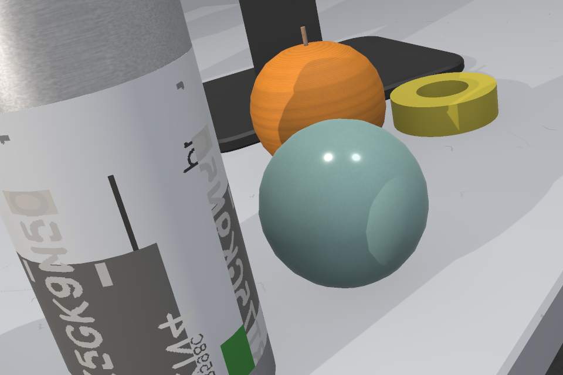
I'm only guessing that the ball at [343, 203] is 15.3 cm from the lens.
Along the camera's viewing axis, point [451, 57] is 48.8 cm out.
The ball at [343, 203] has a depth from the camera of 21.8 cm.
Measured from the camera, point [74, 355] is 18.4 cm away.
